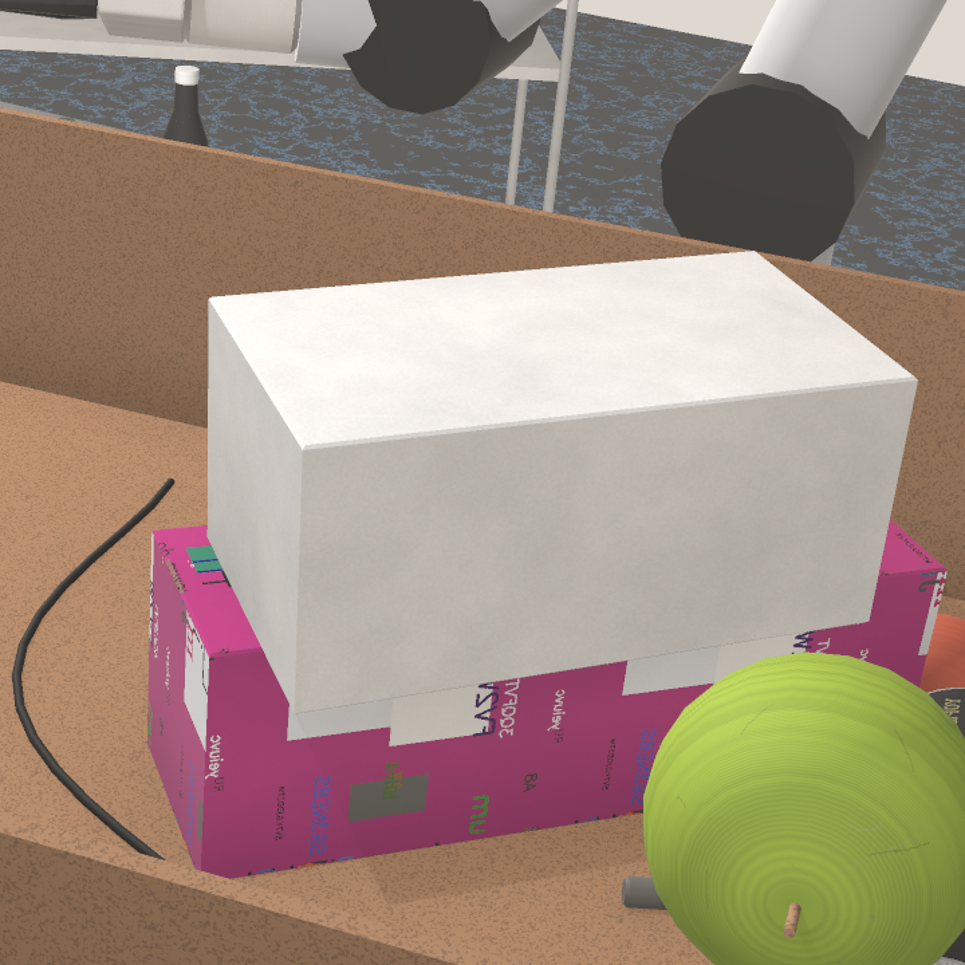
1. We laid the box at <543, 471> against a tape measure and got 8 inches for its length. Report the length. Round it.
8 inches.
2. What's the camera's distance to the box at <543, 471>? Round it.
About 20 inches.
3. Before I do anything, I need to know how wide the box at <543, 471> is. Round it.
About 5 inches.
